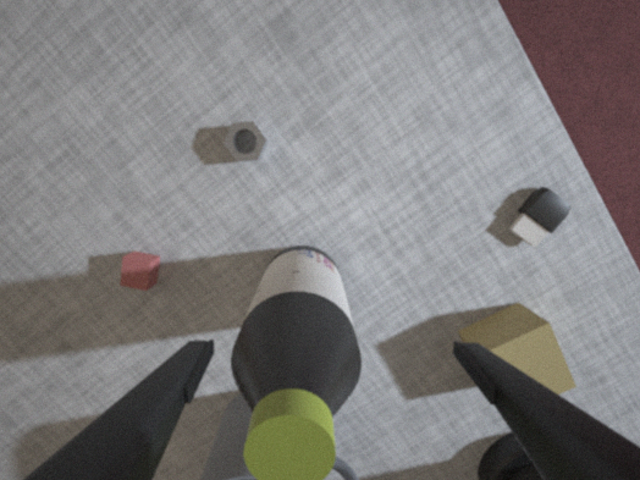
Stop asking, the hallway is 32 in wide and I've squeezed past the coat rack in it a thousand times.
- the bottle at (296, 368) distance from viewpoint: 5 in
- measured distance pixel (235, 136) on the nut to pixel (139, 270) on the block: 4.8 in
